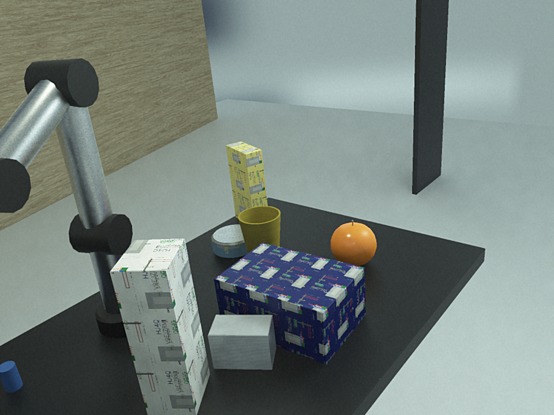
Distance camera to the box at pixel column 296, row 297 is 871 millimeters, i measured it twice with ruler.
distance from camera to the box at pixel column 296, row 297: 871 millimeters
